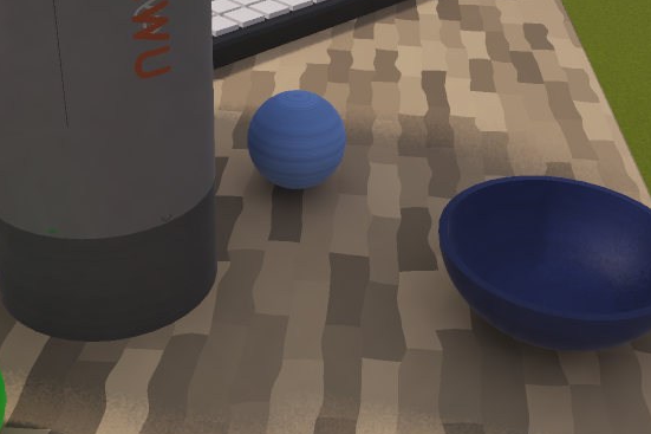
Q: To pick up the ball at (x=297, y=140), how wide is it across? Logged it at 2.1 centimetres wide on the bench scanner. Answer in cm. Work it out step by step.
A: Real size ≈ 2.1 cm (given)
So the width is 2.1 cm.
